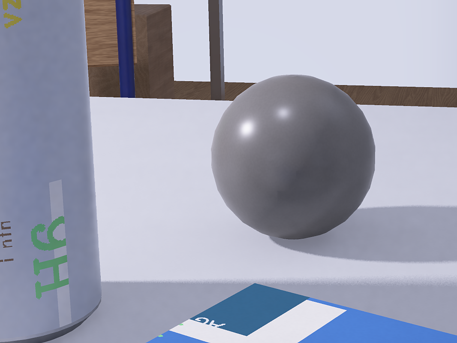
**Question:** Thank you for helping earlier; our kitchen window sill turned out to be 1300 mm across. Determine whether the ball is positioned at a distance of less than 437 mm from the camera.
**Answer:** yes

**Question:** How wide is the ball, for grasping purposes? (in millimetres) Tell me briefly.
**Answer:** Somewhere near 55 mm.

